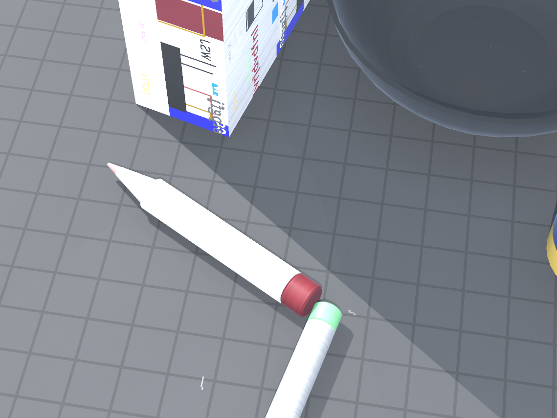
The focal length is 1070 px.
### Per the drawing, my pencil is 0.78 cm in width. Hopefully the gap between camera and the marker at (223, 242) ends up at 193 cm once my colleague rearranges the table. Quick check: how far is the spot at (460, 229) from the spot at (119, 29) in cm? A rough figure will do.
roughly 24 cm

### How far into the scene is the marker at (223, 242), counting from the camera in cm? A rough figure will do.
roughly 54 cm

